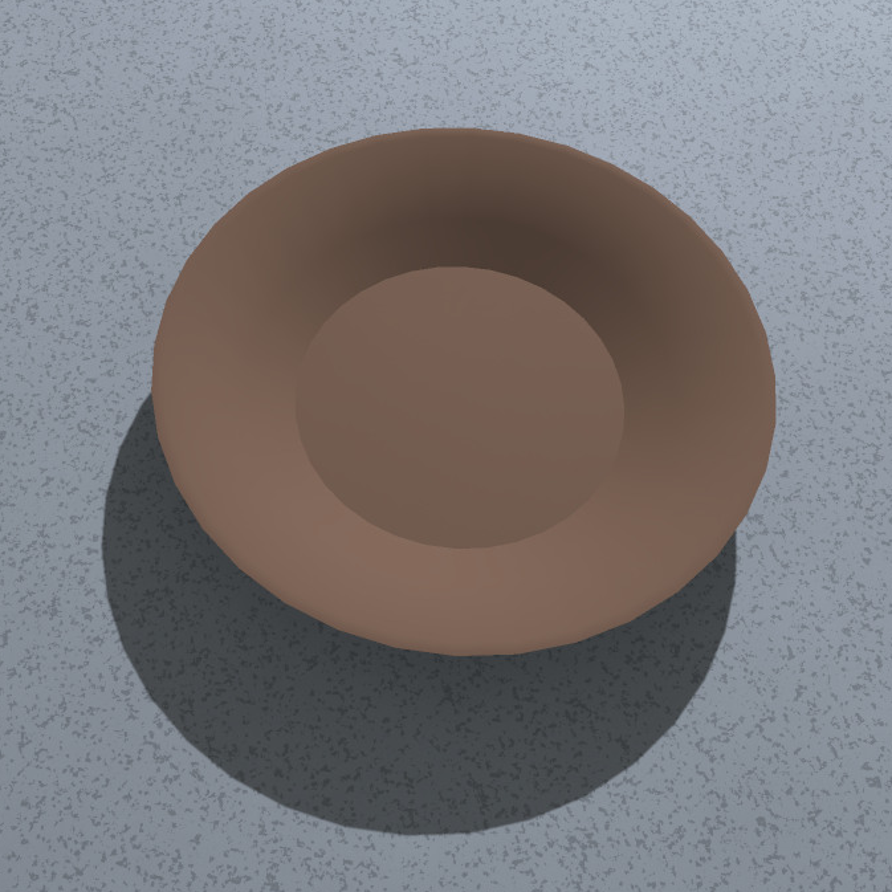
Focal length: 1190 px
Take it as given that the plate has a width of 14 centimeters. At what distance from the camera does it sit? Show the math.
Actual size = 14.0 cm (as stated)
Endpoints: (151, 391), (774, 391)
Size in the image = 774 - 151 = 623 px
Depth = focal length * actual size / size in the image = 1190 * 14.0 / 623 = 26.7 cm
